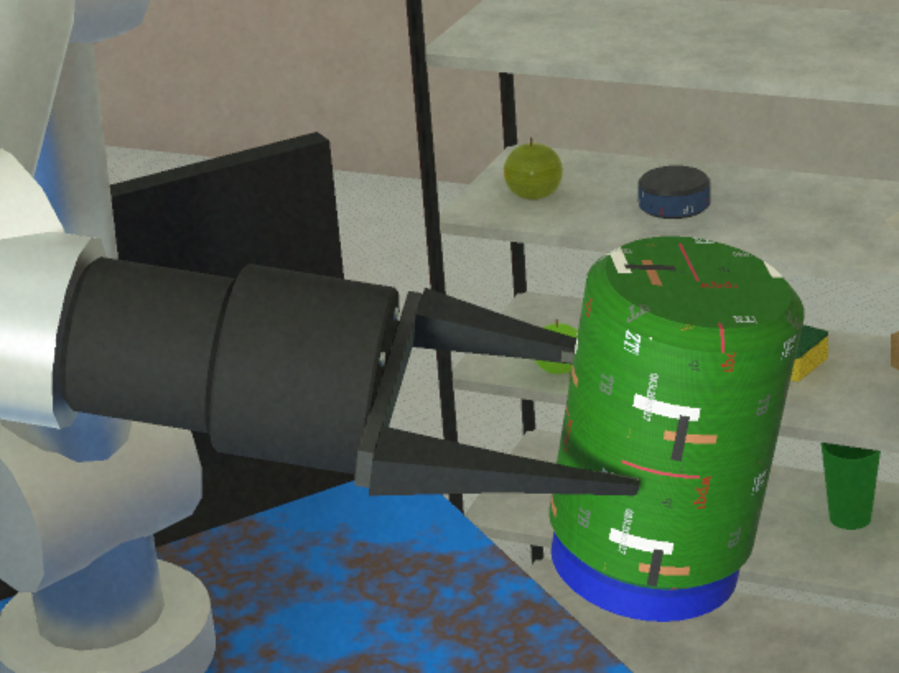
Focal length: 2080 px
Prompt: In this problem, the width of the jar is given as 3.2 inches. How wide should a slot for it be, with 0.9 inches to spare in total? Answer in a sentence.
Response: That comes to 4.1 inches.

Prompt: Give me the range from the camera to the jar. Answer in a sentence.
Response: It's 30 inches away.

